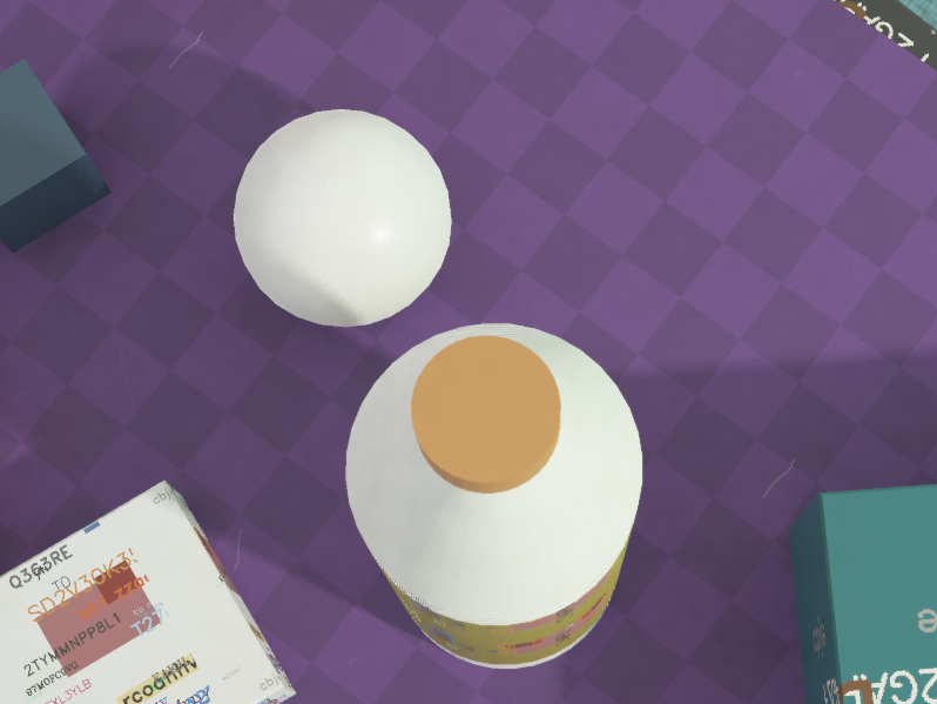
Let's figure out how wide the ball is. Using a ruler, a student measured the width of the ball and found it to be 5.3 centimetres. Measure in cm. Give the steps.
True span = 5.3 cm, as given
So the width is 5.3 cm.
